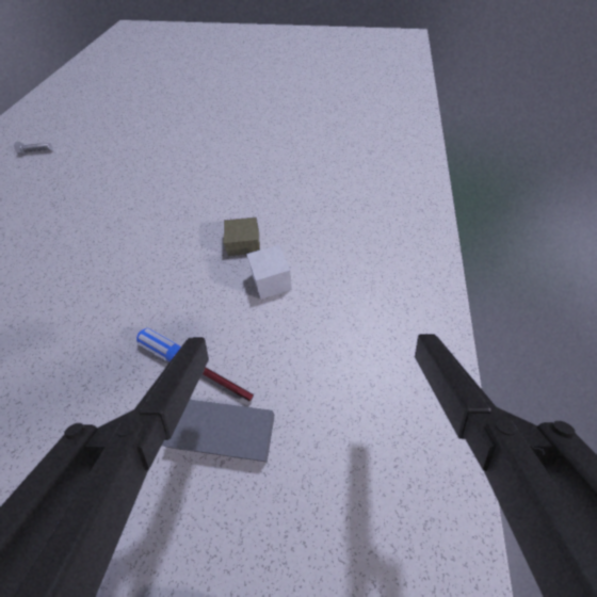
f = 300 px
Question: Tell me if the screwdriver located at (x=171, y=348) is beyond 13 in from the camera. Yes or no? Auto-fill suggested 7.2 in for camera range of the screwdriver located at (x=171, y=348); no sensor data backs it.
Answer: no

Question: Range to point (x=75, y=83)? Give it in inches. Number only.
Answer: 17.6

